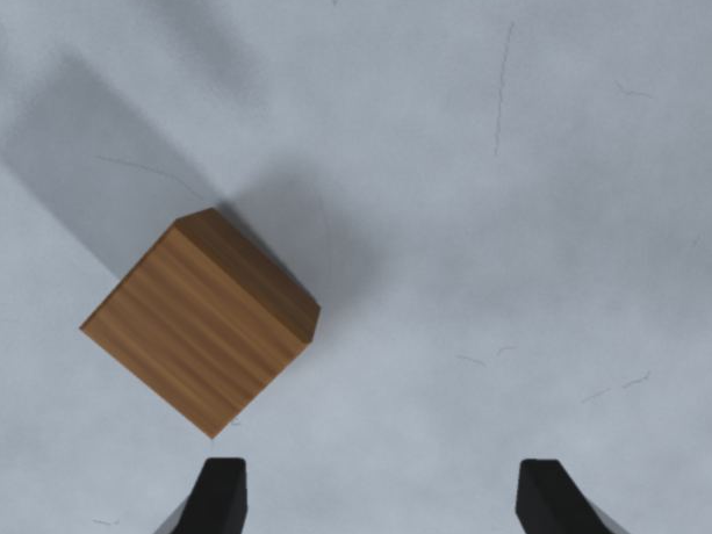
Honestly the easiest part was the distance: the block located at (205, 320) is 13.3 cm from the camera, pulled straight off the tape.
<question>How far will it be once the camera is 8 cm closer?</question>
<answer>5.3 cm</answer>
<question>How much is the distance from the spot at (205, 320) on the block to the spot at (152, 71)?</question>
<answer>8.4 cm</answer>
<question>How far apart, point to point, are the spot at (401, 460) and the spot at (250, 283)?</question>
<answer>9.7 cm</answer>
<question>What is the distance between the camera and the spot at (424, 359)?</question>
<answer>17.3 cm</answer>
